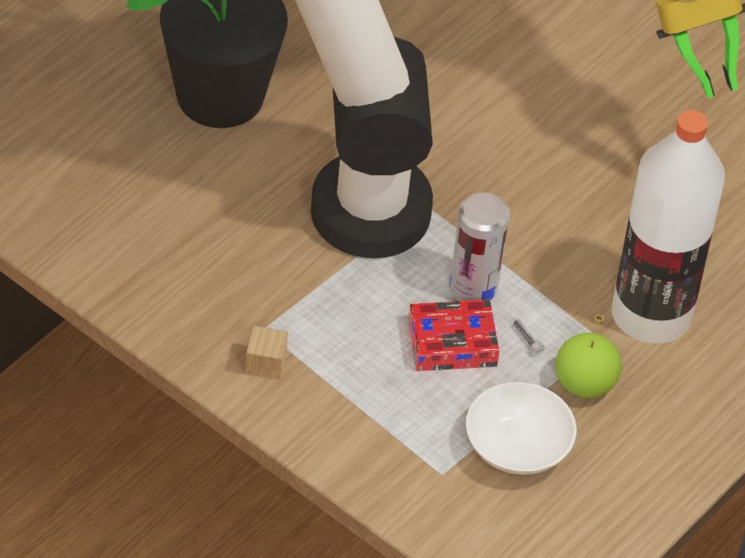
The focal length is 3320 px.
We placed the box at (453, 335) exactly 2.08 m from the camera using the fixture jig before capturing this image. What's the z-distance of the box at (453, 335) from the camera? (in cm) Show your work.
Distance ~ 208.0 cm (from the question)
So the depth is 208.0 cm.
